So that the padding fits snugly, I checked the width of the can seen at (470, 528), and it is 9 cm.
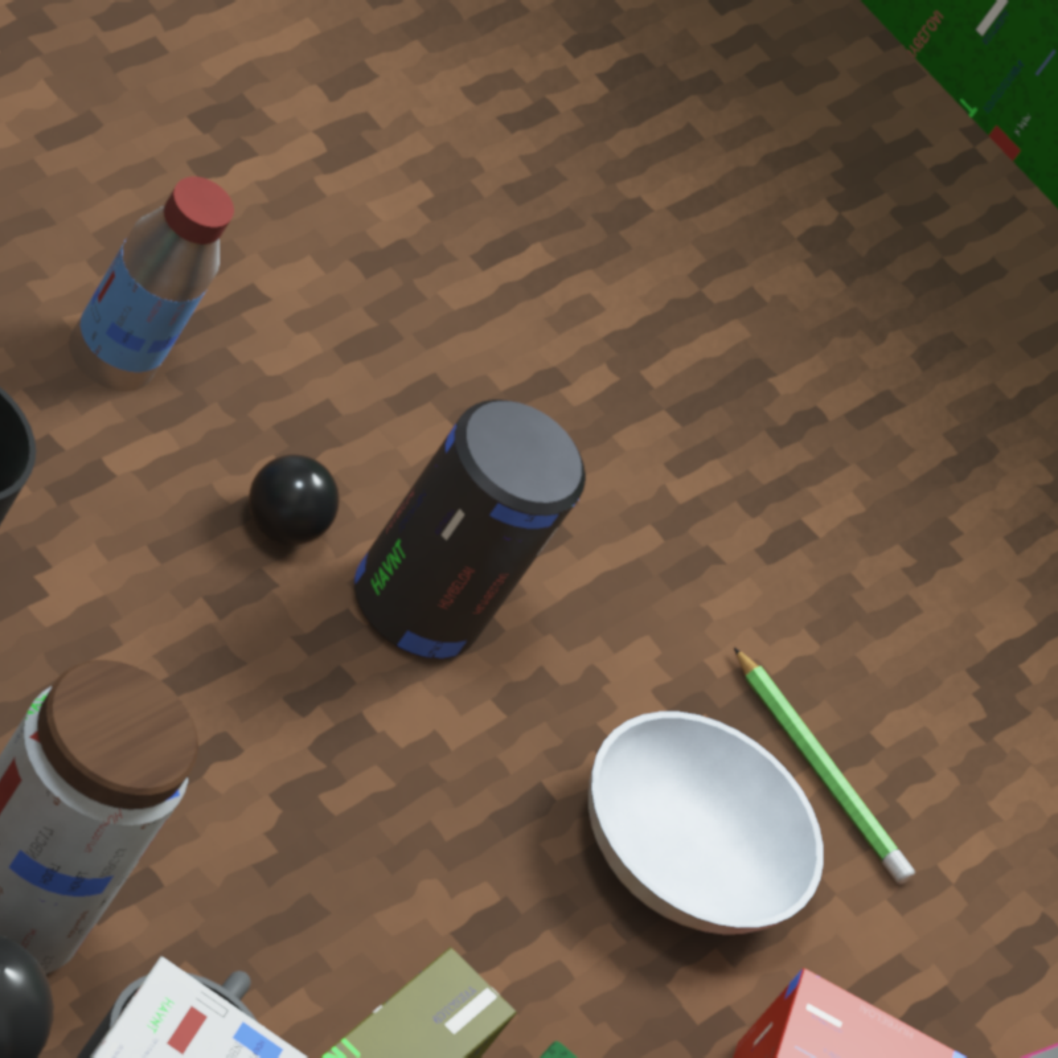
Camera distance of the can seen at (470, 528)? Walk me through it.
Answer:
True size = 9.0 cm (your figure)
Endpoints: (411, 489), (526, 569)
Size in the image = √((526 − 411)² + (569 − 489)²) = 140 px
Focal length ≈ 5110 px
Depth = focal length × true size / size in the image = 5110 × 9.0 / 140 = 328.5 cm
